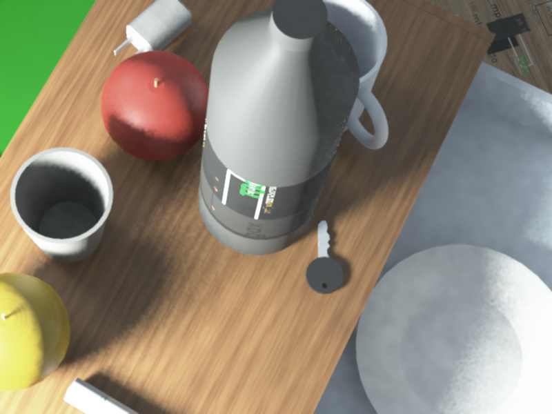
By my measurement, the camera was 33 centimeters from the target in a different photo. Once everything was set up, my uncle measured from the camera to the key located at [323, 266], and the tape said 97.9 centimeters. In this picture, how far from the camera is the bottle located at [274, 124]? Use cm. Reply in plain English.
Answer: The depth is 75.4 centimeters.
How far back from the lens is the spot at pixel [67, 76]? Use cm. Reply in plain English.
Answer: 101.2 centimeters.
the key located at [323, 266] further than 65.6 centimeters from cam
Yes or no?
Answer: yes
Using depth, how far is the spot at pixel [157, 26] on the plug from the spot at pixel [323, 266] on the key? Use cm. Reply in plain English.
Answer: 22.1 centimeters
